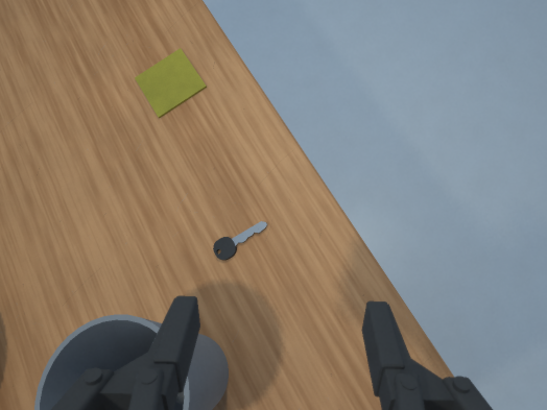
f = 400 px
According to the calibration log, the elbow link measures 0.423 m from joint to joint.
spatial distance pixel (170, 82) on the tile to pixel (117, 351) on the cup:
0.25 m
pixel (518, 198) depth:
1.097 m
